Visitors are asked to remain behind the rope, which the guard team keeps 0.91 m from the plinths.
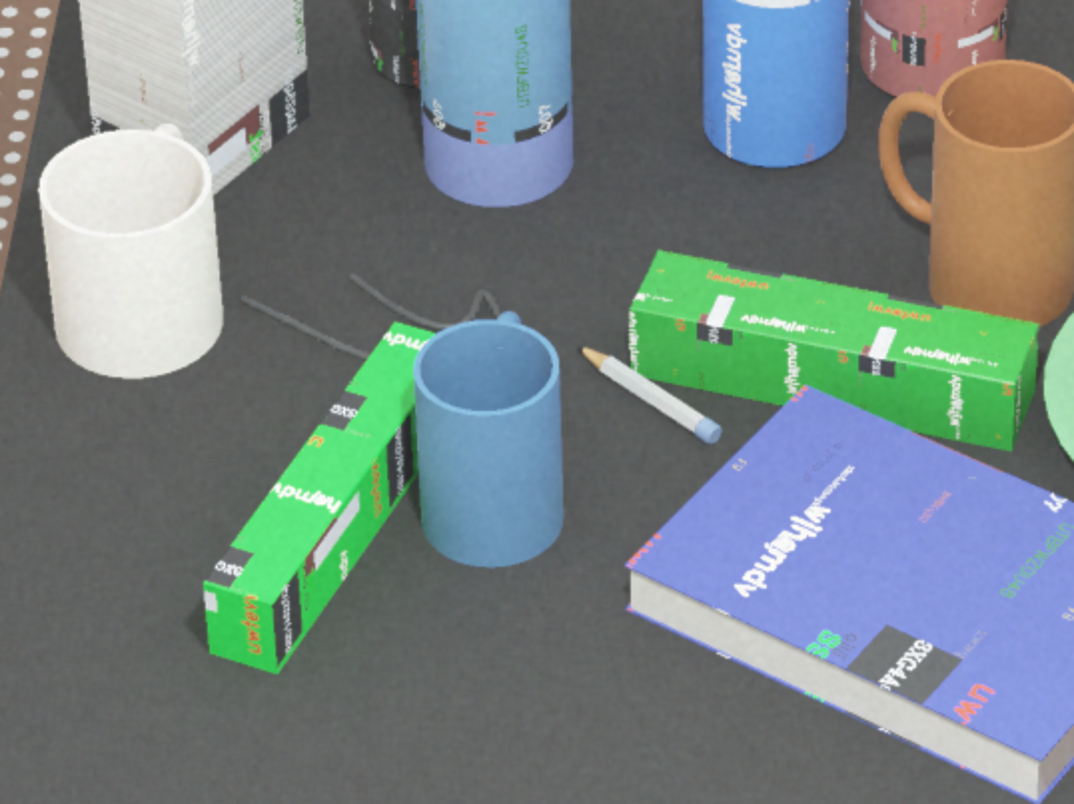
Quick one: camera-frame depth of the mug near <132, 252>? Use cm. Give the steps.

Actual size: about 8.0 cm
Edges: (49, 262), (216, 243)
Size in the image = sqrt((216 - 49)^2 + (262 - 243)^2) = 168 px
Focal length: about 4890 px
Distance from the camera = focal length * actual size / size in the image = 4890 * 8.0 / 168 = 232.9 cm
